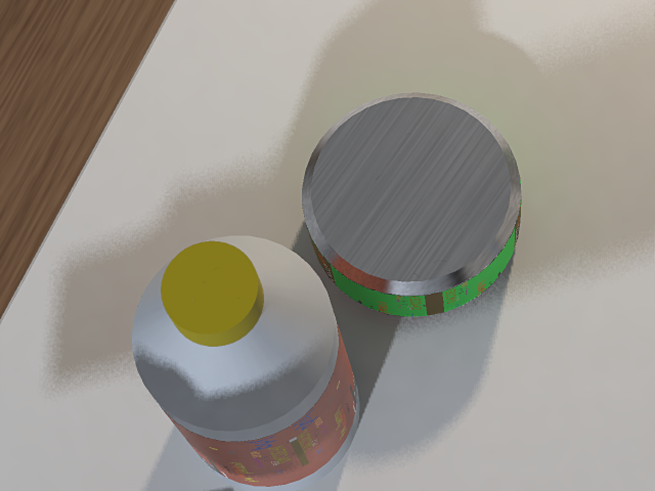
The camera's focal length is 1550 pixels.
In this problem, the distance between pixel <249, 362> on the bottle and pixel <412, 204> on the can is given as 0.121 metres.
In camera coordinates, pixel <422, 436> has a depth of 0.545 metres.
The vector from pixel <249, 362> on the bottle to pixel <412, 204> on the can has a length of 0.121 metres.
